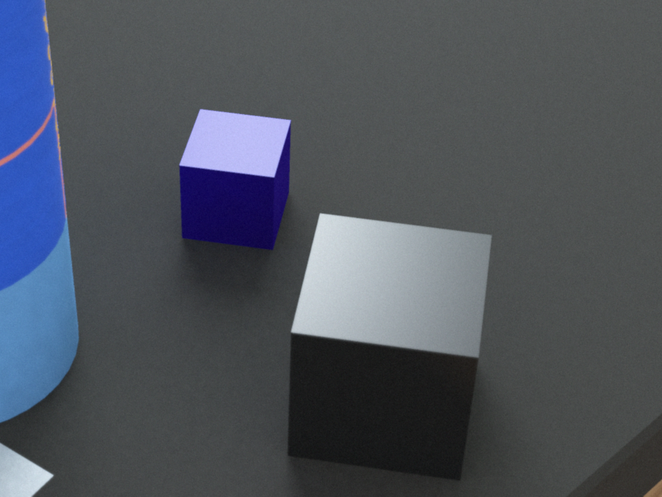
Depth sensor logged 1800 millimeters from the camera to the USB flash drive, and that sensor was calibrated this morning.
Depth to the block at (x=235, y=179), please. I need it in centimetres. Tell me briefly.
38.4 centimetres, roughly.
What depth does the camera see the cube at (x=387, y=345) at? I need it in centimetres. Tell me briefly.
Approximately 31.7 centimetres.
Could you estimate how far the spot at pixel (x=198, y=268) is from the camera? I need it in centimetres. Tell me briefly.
Its depth is about 39.2 centimetres.
